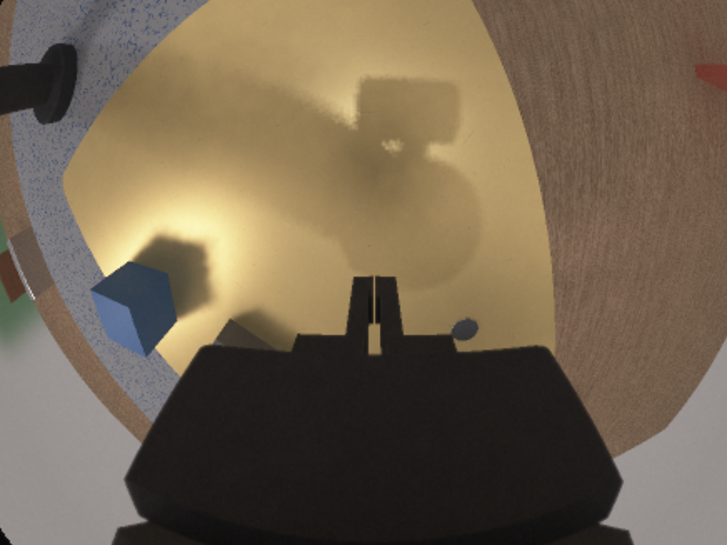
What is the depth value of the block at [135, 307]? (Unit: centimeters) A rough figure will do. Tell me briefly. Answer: The camera is 17cm from the block at [135, 307].
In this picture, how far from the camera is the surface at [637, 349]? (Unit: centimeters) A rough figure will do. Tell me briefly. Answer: Depth: 142cm.
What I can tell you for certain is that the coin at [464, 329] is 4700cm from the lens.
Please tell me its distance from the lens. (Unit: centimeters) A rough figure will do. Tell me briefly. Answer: That 4700cm doesn't fit this picture. I'd estimate 21cm.
